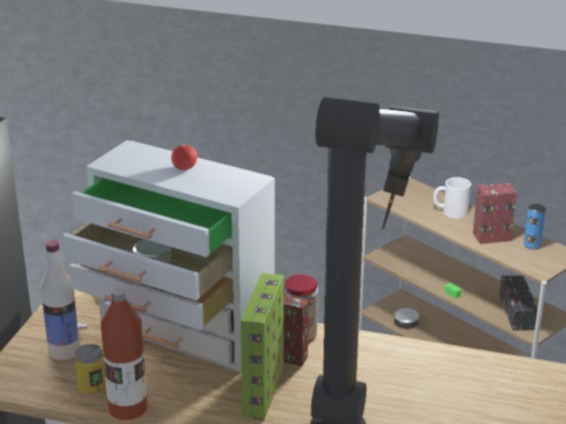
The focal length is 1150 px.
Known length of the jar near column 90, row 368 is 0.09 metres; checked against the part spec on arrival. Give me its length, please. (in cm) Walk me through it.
Actual span ≈ 9.0 cm (your figure)
Answer: 9.0 cm
